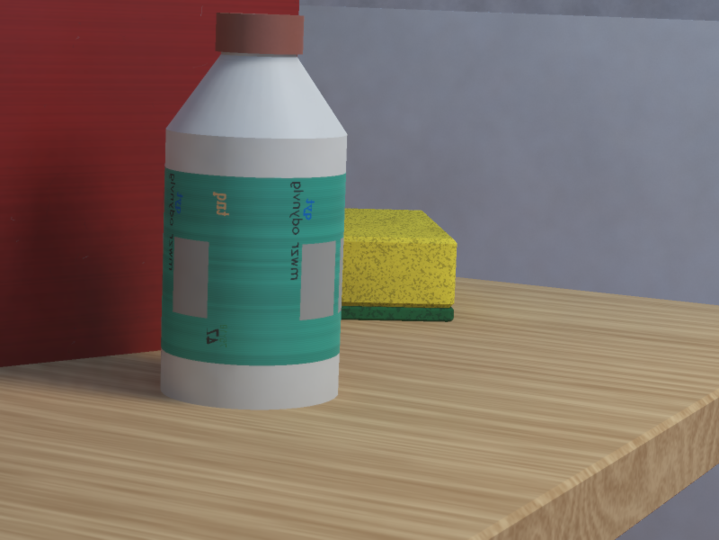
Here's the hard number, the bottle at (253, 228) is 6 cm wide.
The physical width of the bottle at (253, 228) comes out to 6 cm.
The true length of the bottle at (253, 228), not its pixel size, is 13 cm.
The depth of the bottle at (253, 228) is 59 cm.
